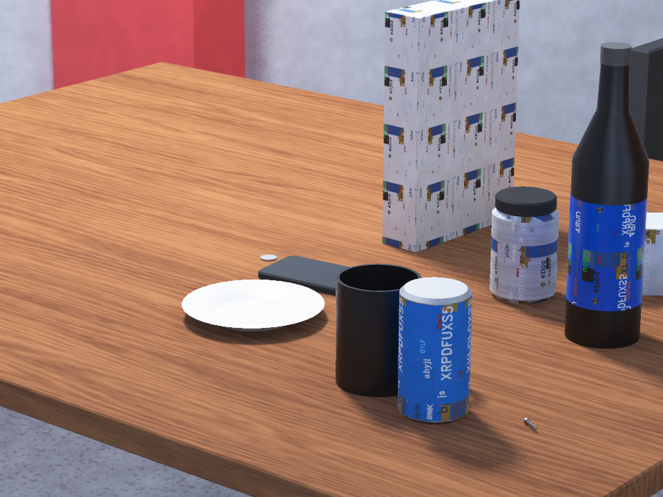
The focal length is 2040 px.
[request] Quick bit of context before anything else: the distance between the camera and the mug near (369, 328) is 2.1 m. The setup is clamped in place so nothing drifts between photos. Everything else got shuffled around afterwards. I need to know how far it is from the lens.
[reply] The camera is 2.1 m from the mug near (369, 328).
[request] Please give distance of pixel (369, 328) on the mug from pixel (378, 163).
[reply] Straight line: 0.89 m.
